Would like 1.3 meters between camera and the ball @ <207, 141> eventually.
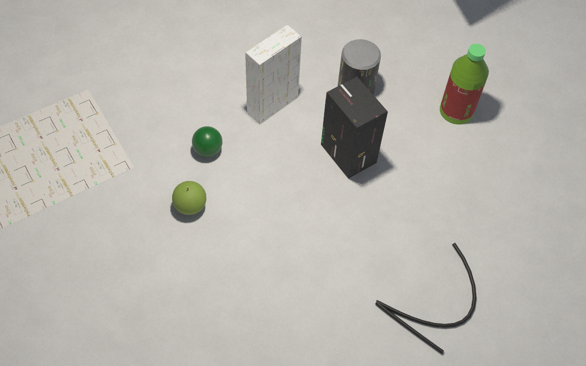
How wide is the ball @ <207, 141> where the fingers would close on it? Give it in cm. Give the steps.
Distance ≈ 148.5 cm
Opposite edges: (192, 141), (222, 141)
Apparent size = 222 - 192 = 30 px
Focal length ≈ 810 px
Real size = distance × apparent size / focal length = 148.5 × 30 / 810 = 5.5 cm
